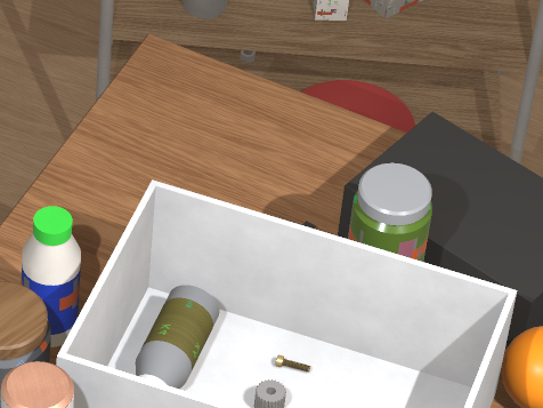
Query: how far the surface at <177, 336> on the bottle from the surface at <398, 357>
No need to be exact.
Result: approx. 0.2 metres
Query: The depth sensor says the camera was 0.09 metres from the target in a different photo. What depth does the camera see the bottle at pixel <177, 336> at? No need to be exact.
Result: approx. 2.2 metres
